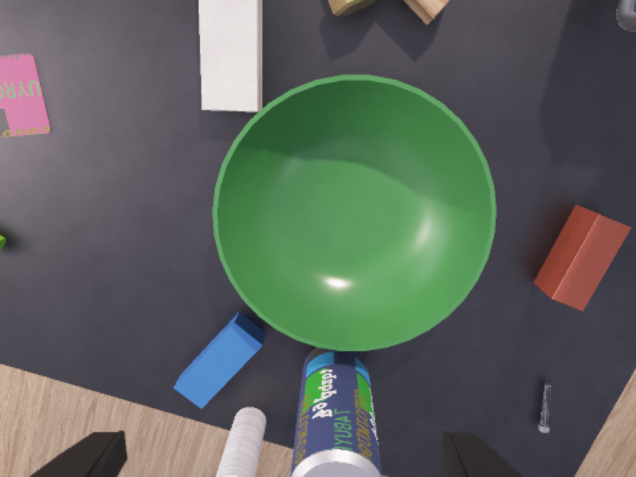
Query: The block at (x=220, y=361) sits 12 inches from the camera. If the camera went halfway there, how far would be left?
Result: 6 inches
